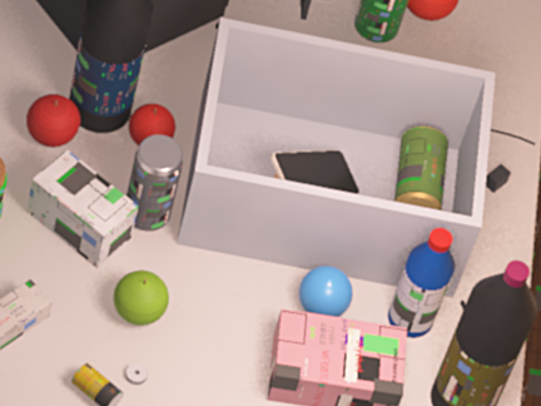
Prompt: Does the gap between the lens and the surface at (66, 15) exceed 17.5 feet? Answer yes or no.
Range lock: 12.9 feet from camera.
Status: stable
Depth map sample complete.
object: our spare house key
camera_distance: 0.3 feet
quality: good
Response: no

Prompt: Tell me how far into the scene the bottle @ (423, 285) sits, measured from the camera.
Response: 12 feet.

